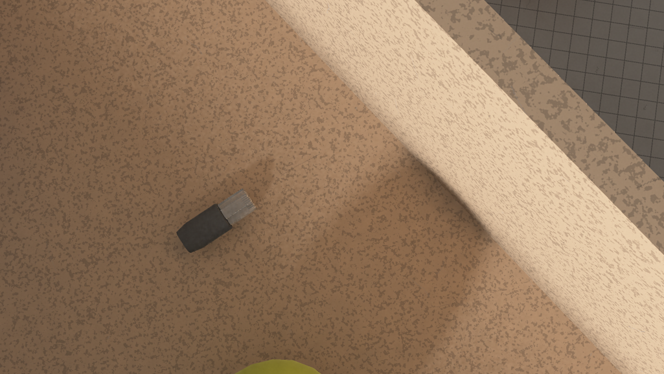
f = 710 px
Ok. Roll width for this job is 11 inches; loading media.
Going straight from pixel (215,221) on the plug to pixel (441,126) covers 5 inches.
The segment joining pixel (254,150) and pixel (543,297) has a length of 6.3 inches.
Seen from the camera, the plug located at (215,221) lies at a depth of 13.5 inches.
